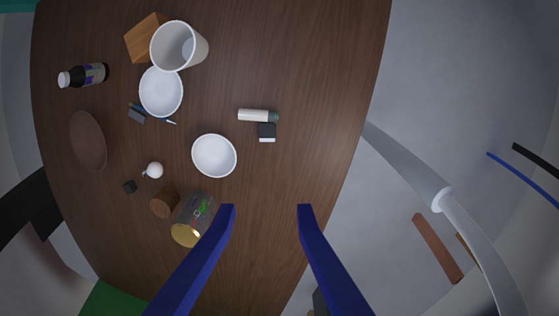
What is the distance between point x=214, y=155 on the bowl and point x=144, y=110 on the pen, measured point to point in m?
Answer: 0.18 m
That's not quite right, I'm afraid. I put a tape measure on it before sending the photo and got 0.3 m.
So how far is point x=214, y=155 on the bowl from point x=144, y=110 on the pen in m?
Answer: 0.3 m
